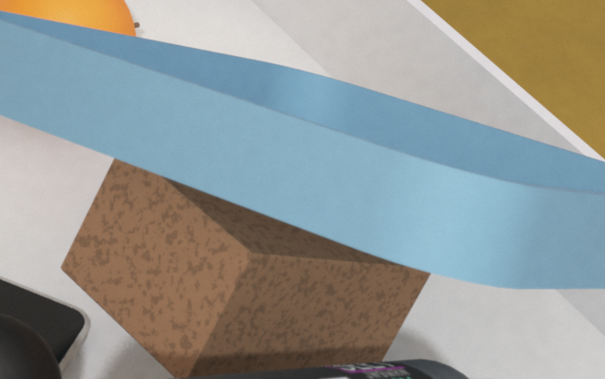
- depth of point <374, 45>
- Roughly 85 cm.
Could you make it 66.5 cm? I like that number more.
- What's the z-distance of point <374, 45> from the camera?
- Roughly 85 cm.
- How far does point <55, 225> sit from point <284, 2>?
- Roughly 22 cm.
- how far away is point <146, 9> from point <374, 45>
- Roughly 13.1 cm.
